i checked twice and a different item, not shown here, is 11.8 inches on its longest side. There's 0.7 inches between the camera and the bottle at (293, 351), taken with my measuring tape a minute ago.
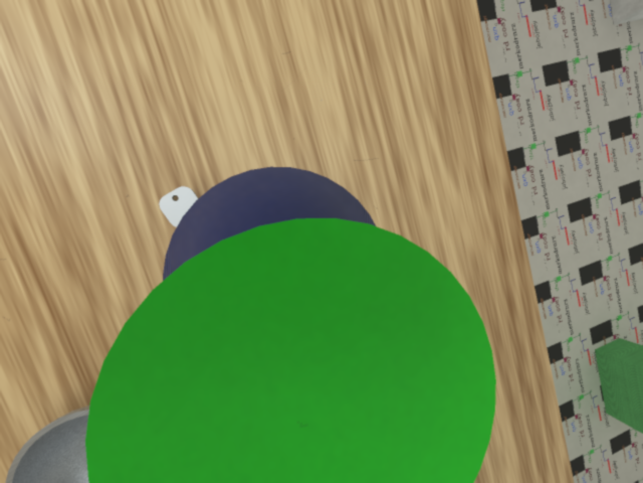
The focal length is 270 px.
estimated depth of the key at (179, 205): 6.4 inches
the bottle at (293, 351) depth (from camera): 0.7 inches
